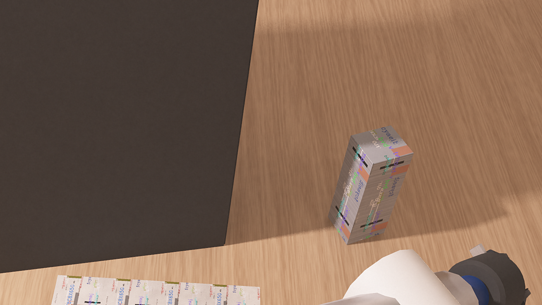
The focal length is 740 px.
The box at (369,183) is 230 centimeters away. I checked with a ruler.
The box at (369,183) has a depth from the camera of 230 centimeters.
